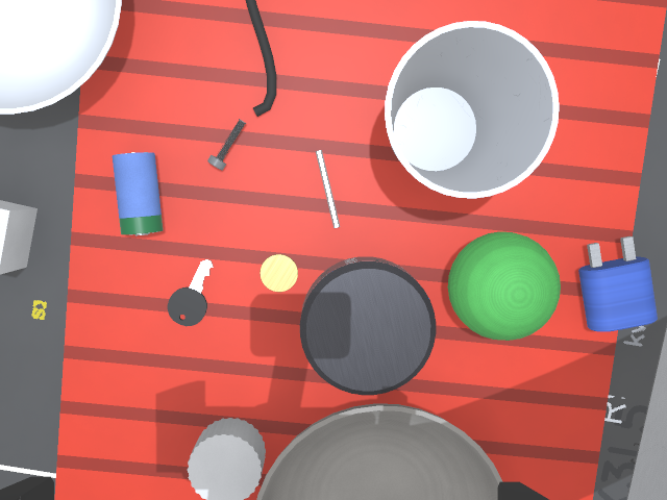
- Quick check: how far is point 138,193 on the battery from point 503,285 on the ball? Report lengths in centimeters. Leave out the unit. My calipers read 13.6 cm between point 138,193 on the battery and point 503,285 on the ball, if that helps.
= 13.6
